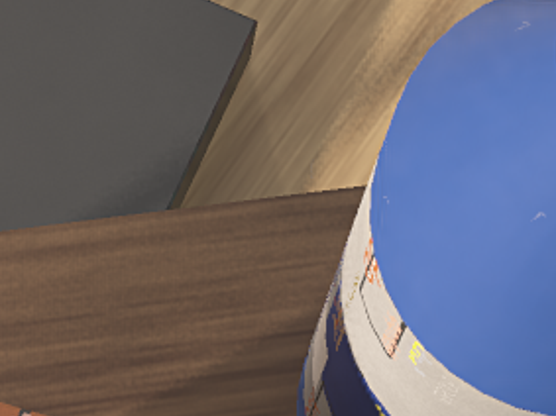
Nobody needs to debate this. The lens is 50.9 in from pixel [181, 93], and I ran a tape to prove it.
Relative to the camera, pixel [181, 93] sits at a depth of 50.9 in.
